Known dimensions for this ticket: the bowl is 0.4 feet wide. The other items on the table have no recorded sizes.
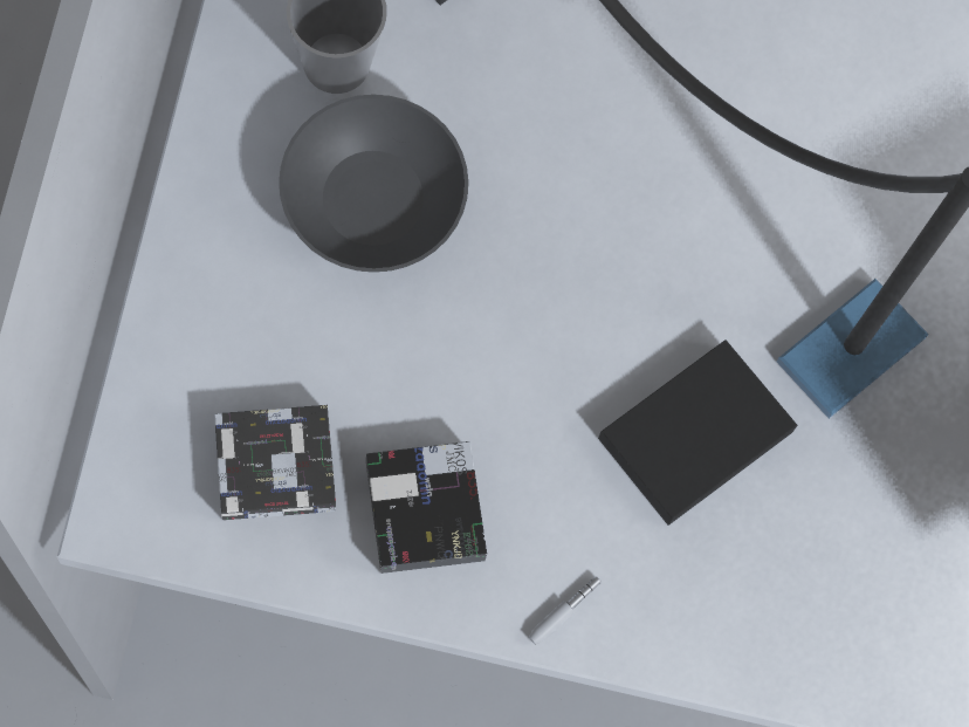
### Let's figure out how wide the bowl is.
0.4 feet.

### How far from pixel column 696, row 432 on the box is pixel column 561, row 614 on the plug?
Roughly 0.5 feet.

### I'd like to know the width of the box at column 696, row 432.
Roughly 0.2 feet.

